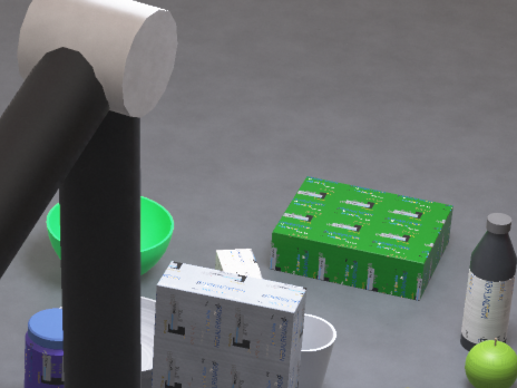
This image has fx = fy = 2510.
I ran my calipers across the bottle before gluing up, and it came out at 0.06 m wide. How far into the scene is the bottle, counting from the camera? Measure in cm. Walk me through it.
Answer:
Physical size ≈ 6.0 cm (given)
Edge pixels: (468, 279), (513, 285)
Size in pixels = √((513 − 468)² + (285 − 279)²) = 45 px
Distance from the camera = focal length × physical size ÷ size in pixels = 2510 × 6.0 ÷ 45 = 334.7 cm
